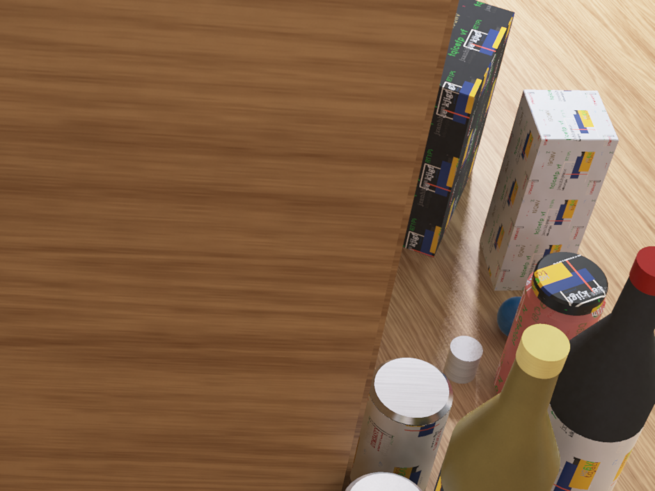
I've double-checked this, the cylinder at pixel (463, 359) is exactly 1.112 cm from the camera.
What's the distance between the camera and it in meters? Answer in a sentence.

I think there's been a mix-up: it looks like 1.112 m, not 1.112 cm.

